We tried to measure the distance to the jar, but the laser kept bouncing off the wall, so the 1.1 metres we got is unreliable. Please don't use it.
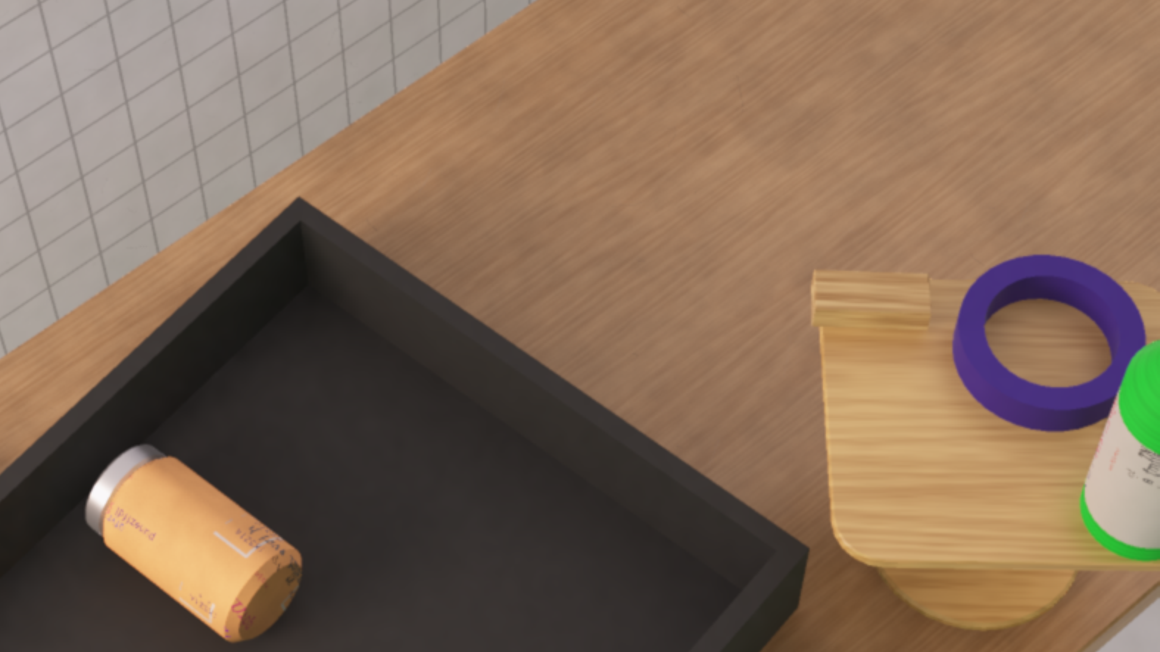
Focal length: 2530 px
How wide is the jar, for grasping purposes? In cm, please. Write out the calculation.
Distance ≈ 150.1 cm
Opposite edges: (159, 585), (227, 498)
Size in pixels = √((227 - 159)² + (585 - 498)²) = 110 px
True size = distance · size in pixels / focal length = 150.1 · 110 / 2530 = 6.5 cm
